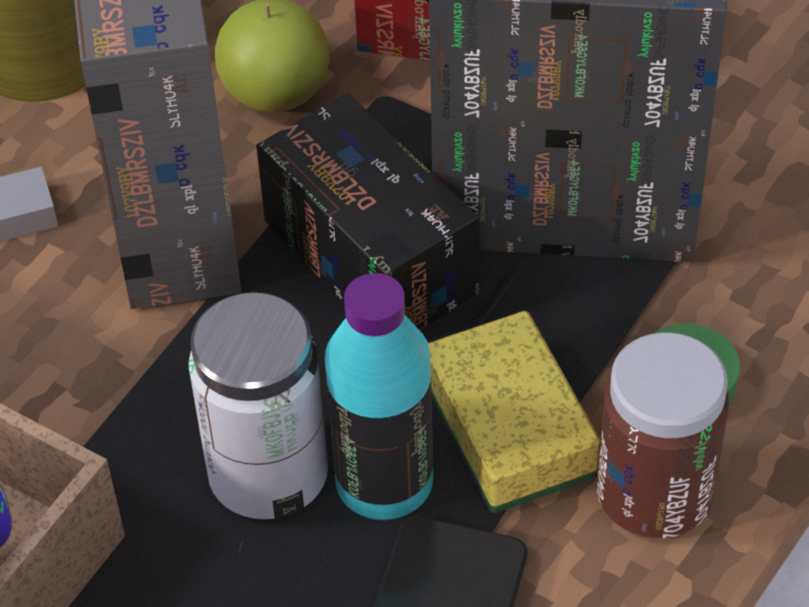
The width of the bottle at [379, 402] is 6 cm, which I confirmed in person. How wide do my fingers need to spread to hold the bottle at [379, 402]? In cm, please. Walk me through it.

True size ≈ 6.0 cm (given)
No estimate is needed, so the answer is 6.0 cm.
